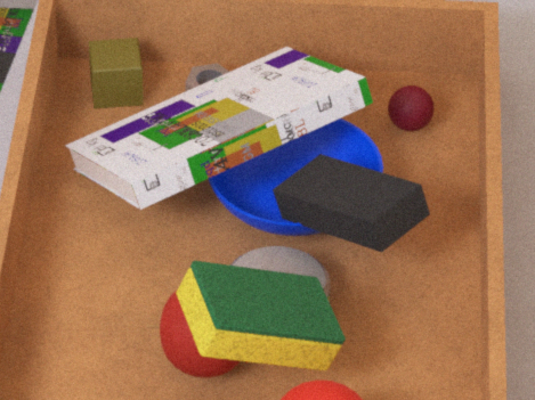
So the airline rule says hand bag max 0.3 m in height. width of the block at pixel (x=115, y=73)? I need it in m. Approx. 0.04 m
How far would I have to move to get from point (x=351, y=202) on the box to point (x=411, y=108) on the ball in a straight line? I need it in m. Approx. 0.2 m
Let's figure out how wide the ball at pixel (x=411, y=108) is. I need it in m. Approx. 0.04 m
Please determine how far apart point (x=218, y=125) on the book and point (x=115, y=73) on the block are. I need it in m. Approx. 0.16 m
